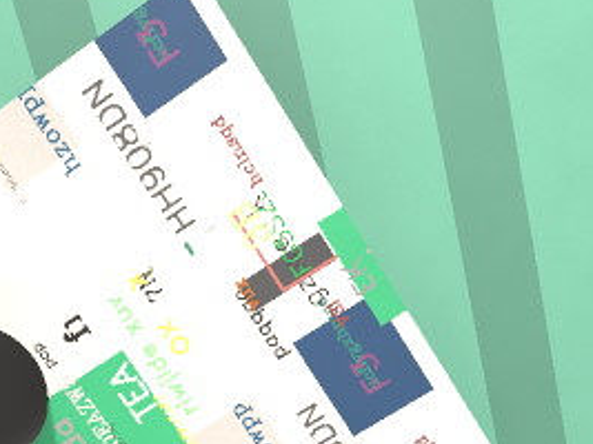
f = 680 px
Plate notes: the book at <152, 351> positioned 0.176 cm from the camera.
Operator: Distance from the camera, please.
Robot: I think there's been a mix-up: it looks like 0.176 m, not 0.176 cm.
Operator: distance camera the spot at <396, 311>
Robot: 0.175 m
